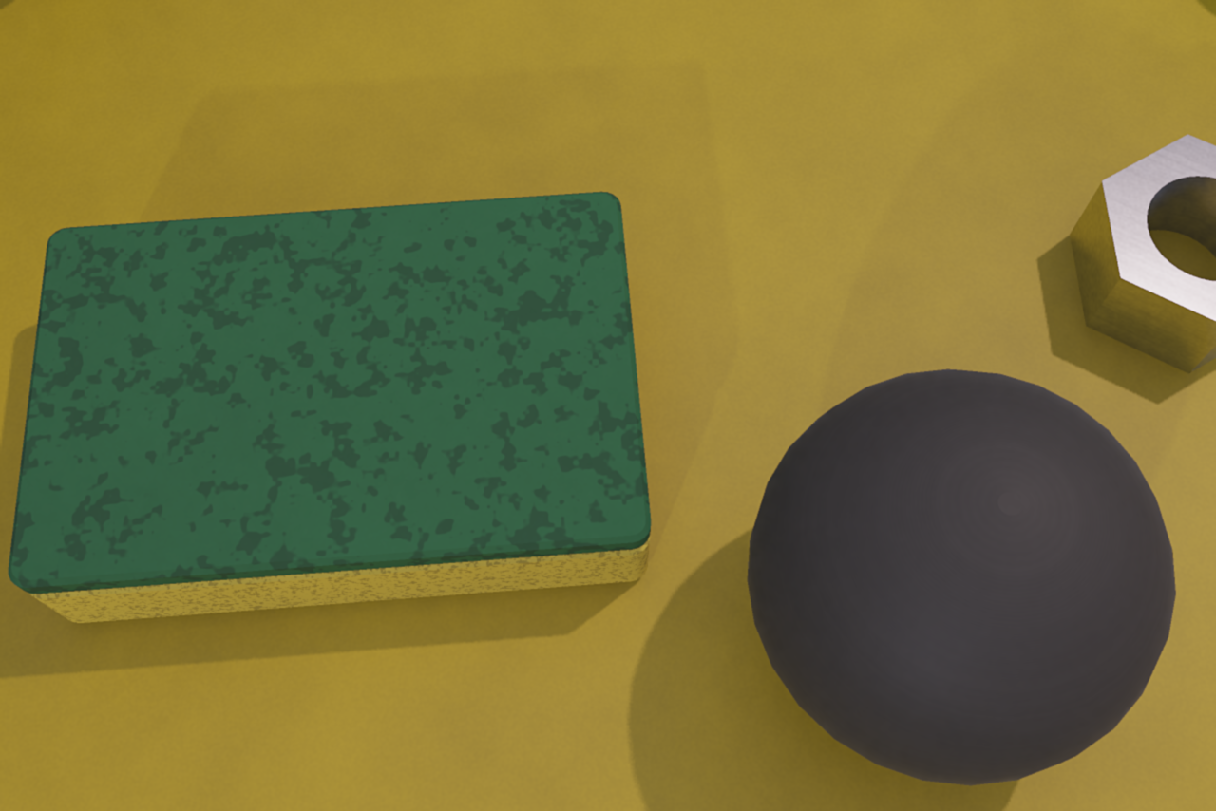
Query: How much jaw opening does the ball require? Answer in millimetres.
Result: 63
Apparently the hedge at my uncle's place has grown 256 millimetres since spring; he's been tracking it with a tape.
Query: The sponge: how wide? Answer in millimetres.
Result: 75
